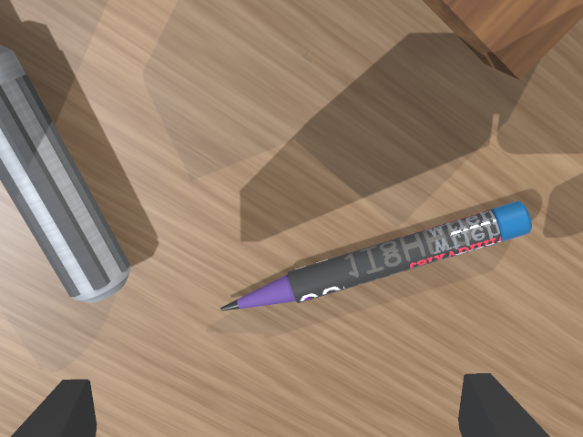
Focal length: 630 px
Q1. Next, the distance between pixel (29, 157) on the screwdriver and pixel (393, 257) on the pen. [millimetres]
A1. 110 millimetres

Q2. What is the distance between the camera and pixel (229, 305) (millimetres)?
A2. 206 millimetres

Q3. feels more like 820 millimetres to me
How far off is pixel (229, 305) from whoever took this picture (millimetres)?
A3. 206 millimetres

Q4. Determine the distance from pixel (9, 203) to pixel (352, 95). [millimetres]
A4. 112 millimetres

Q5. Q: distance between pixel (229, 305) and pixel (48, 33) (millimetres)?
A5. 98 millimetres

